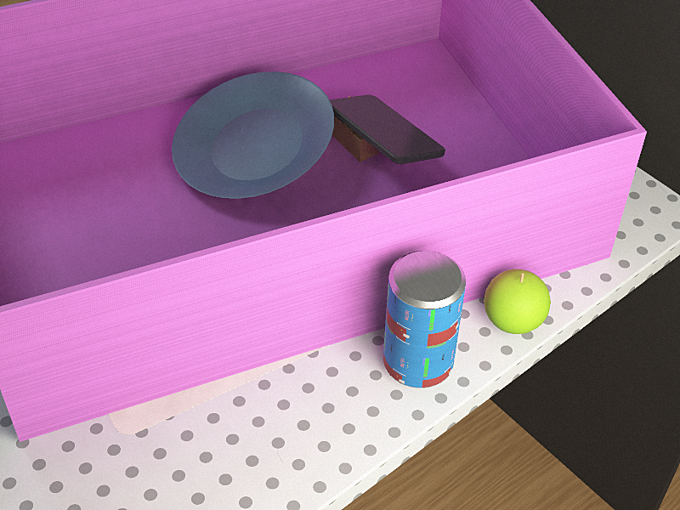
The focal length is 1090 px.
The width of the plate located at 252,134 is 18 centimetres.
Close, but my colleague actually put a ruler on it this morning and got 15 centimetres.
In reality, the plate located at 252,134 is 15 centimetres wide.
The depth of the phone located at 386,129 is 98 centimetres.
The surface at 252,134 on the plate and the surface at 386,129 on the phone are 12 centimetres apart.
